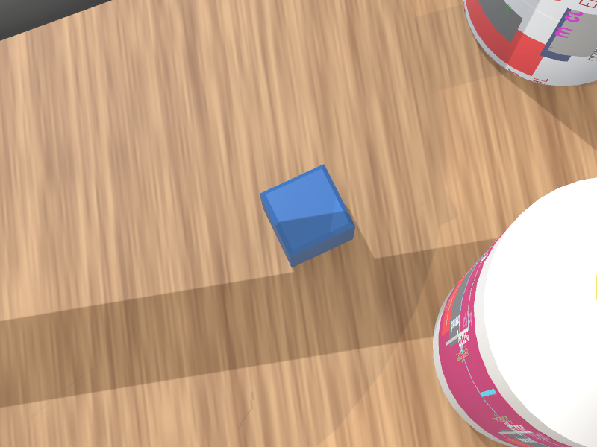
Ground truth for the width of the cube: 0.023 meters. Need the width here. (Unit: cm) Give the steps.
True span ≈ 2.3 cm (given)
Answer: 2.3 cm
